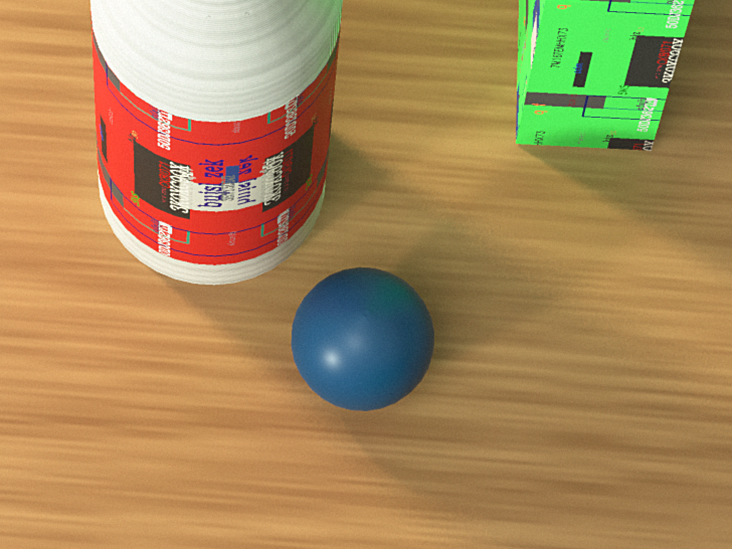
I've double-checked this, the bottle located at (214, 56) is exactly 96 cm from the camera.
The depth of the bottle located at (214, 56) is 96 cm.
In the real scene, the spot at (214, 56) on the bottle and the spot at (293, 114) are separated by 4.4 cm, point to point.
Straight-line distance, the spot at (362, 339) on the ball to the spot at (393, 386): 1.7 cm.
